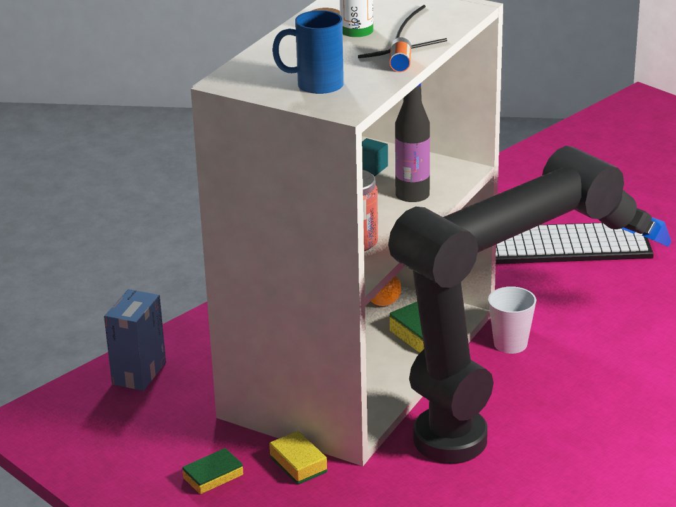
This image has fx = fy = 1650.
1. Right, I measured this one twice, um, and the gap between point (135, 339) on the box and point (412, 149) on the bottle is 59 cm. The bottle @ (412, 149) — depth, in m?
2.79 m from the camera.
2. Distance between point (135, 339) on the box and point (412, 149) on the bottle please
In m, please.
The stated value is 0.59 m.
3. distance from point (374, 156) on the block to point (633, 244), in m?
0.68 m
